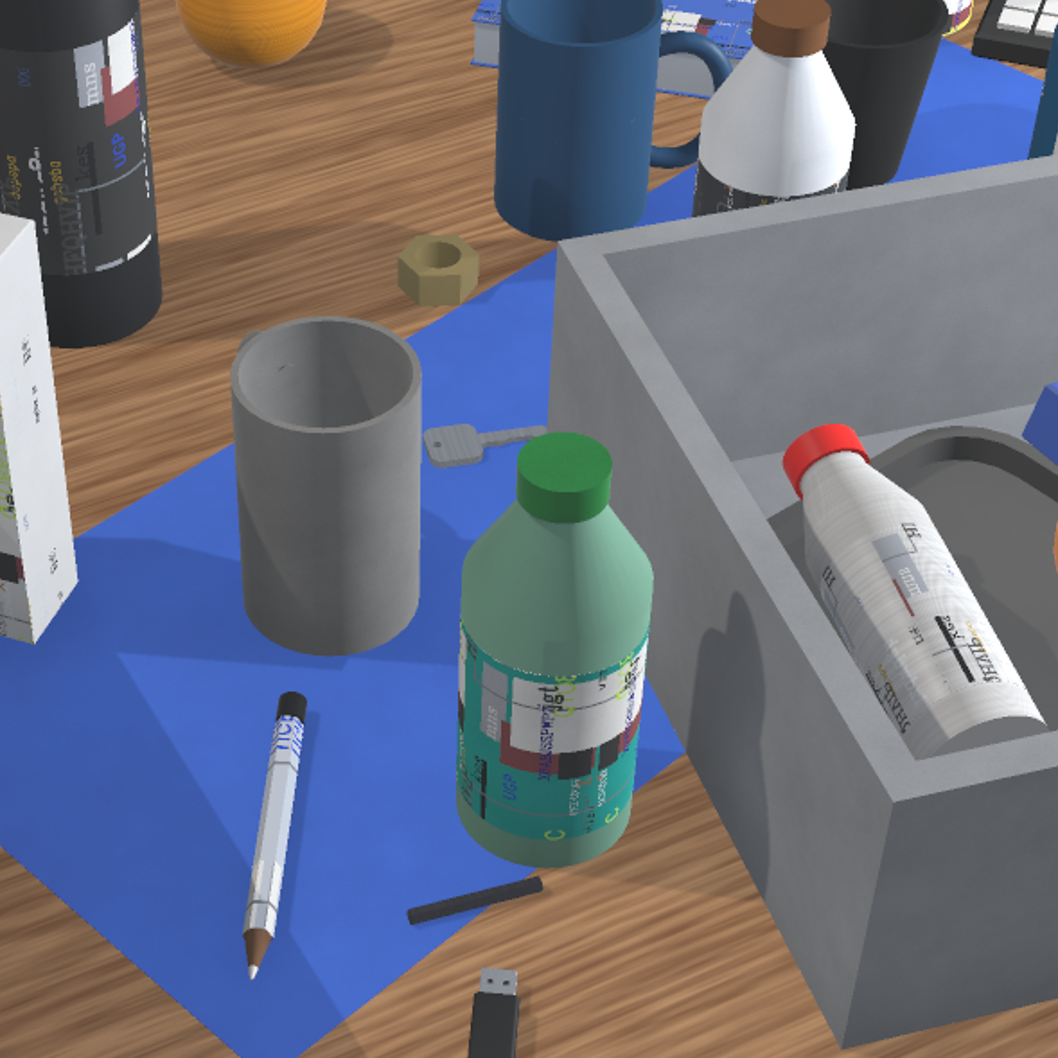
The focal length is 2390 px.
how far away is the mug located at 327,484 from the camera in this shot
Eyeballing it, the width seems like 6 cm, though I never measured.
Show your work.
Real size: about 6.7 cm
Endpoints: (238, 485), (419, 485)
Size in the image = 419 - 238 = 181 px
Distance = focal length * real size / size in the image = 2390 * 6.7 / 181 = 88.5 cm
